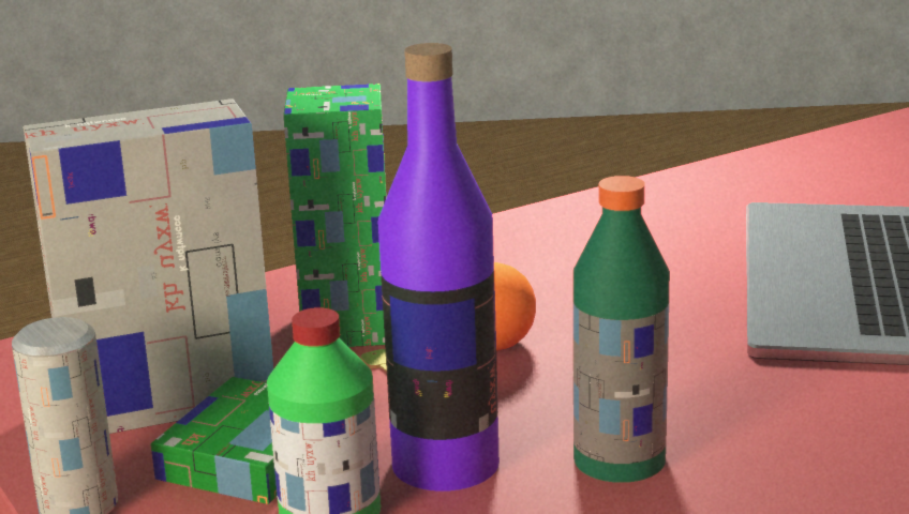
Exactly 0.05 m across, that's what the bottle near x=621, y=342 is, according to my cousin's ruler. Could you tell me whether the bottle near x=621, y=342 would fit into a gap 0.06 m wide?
yes
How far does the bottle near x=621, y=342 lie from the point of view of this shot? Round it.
0.8 m
